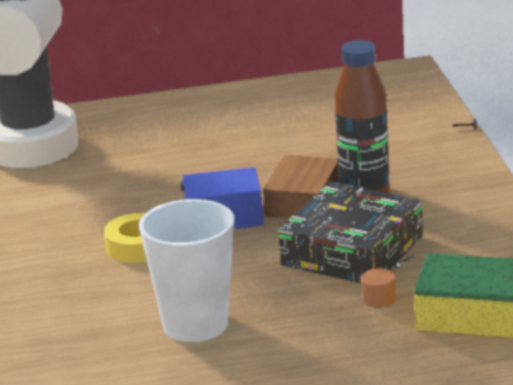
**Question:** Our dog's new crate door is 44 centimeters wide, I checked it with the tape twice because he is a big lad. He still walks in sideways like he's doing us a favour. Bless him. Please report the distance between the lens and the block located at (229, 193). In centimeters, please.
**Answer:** 181 centimeters

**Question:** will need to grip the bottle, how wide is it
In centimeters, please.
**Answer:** 5 centimeters

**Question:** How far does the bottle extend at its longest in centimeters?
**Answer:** 14 centimeters

